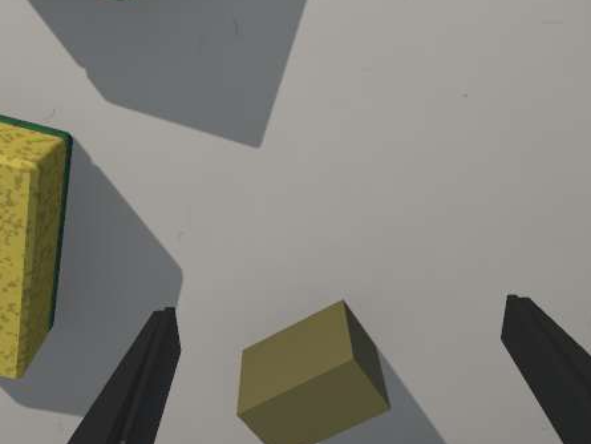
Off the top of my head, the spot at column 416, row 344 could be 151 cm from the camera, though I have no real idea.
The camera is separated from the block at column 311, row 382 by 21 cm.
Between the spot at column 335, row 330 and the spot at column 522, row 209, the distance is 9 cm.
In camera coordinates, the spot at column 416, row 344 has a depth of 26 cm.
